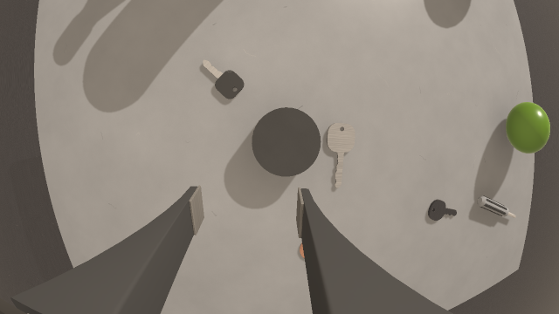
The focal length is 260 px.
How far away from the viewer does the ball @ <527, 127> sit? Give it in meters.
0.204 meters
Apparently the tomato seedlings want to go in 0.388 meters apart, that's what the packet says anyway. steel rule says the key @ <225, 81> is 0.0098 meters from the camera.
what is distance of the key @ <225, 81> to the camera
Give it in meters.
I think there's been a mix-up: it looks like 0.213 meters, not 0.0098 meters.
